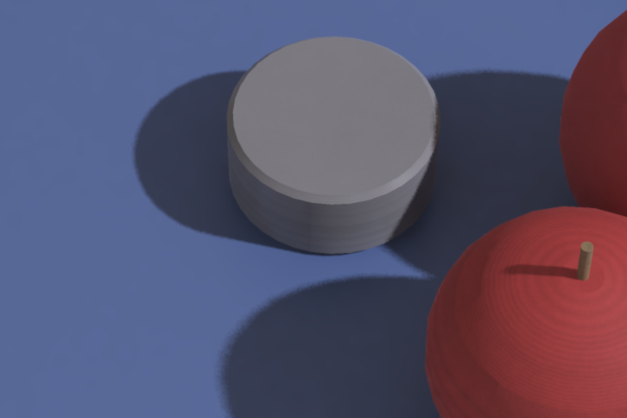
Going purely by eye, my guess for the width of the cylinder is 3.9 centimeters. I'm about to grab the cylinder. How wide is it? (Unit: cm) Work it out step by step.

Distance from the camera ≈ 58.1 cm
Edges: (228, 145), (438, 145)
Span in pixels = 438 − 228 = 210 px
Focal length ≈ 2530 px
True span = distance from the camera × span in pixels ÷ focal length = 58.1 × 210 ÷ 2530 = 4.8 cm
